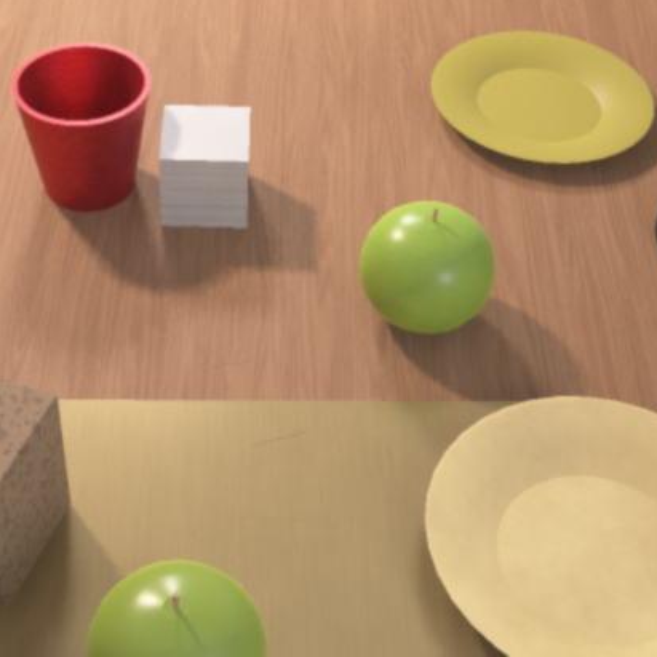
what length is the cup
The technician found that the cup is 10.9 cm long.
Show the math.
Real size = 10.9 cm, as given
So the length is 10.9 cm.
